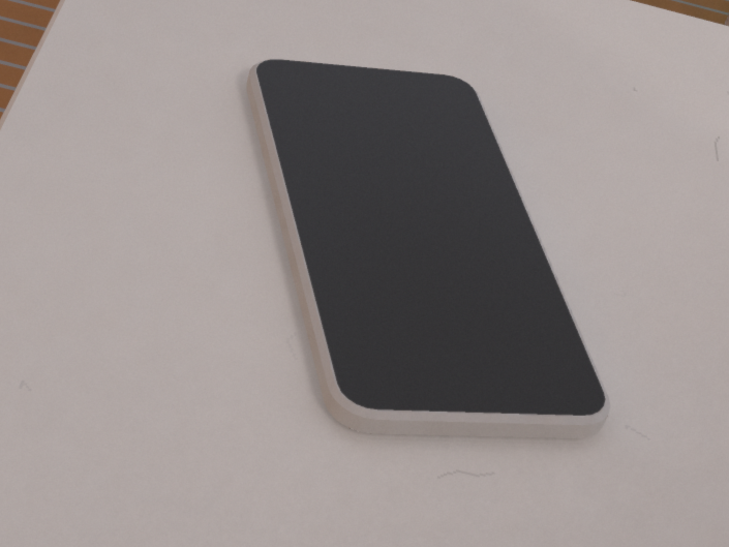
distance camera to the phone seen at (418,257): 46.7 cm.
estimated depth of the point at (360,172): 49.3 cm.
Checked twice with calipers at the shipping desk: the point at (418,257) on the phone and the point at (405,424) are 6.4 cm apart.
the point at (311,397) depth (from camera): 41.8 cm.
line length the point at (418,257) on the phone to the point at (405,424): 6.4 cm.
